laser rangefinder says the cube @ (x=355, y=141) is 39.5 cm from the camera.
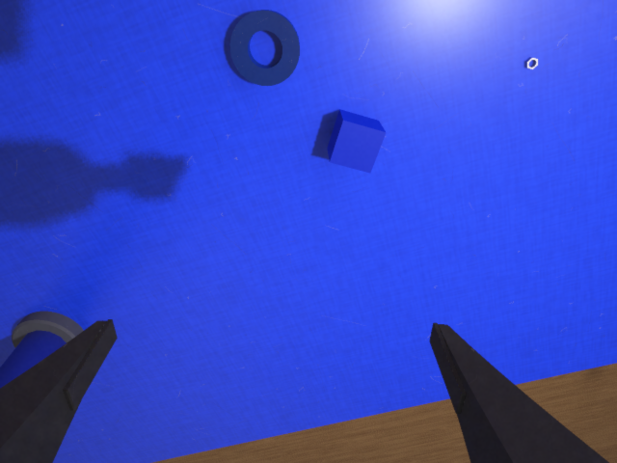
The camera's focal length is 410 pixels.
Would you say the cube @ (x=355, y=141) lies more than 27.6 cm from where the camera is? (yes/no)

Yes

